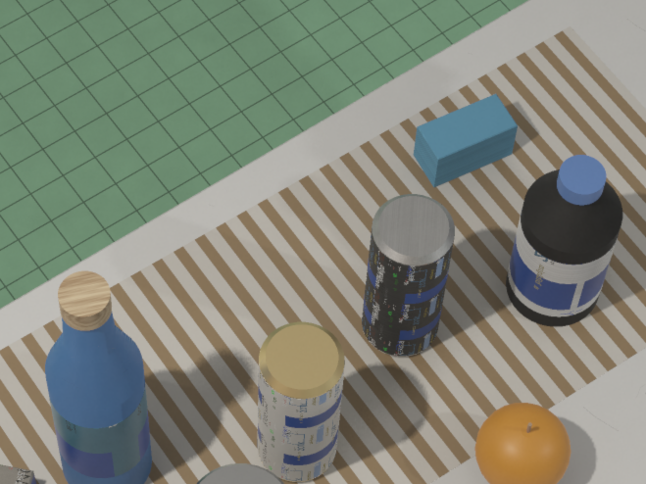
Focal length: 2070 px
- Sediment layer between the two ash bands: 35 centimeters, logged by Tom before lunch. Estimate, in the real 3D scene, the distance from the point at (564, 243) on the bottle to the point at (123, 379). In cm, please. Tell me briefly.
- Roughly 31cm.
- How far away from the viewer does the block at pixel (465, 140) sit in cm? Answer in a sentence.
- That's 147cm.
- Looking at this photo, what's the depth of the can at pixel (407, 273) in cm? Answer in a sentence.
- I'd estimate 132cm.
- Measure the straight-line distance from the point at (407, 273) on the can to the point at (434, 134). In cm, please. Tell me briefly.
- 18cm
